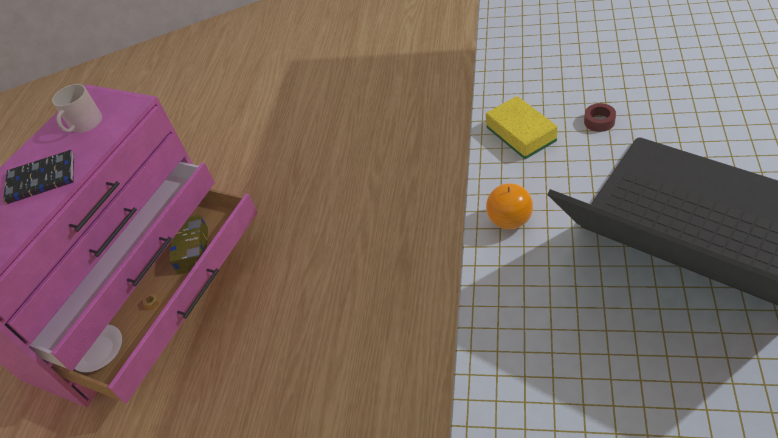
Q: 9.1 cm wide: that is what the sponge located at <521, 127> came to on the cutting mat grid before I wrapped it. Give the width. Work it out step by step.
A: True size = 9.1 cm (your figure)
There's nothing to calculate: the width is 9.1 cm.
